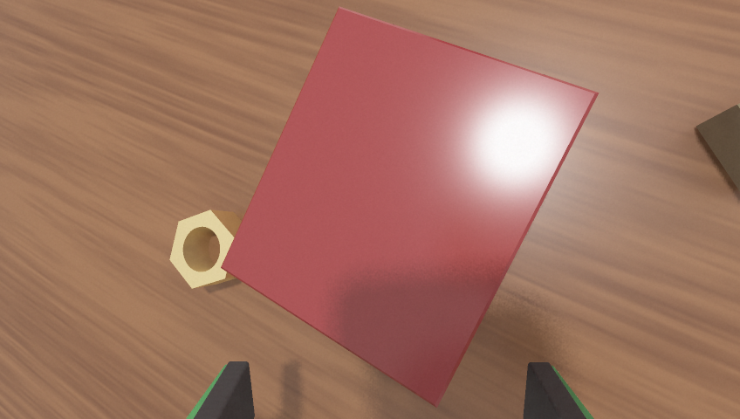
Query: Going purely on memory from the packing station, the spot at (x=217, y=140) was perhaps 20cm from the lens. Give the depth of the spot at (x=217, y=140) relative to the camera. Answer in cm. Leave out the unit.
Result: 19.6
